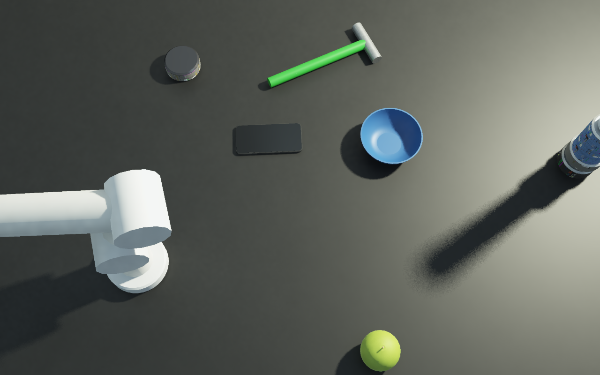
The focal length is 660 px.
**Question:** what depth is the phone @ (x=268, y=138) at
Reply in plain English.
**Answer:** About 1538 mm.

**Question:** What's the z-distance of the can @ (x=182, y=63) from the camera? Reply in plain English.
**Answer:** Depth: 1582 mm.

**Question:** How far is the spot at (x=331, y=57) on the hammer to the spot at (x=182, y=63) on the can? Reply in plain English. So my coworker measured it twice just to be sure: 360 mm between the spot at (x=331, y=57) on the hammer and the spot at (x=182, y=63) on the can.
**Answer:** That's given as 360 mm.

